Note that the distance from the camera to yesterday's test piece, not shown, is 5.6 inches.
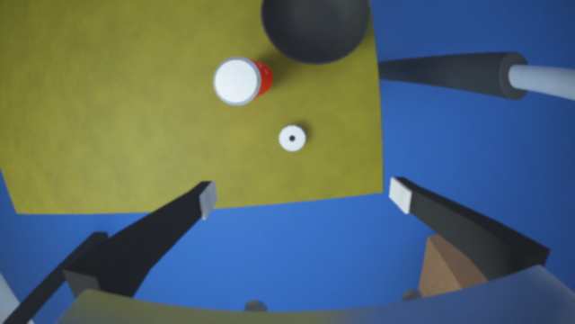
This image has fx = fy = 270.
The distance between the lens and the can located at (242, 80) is 10.8 inches.
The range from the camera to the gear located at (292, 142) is 16.4 inches.
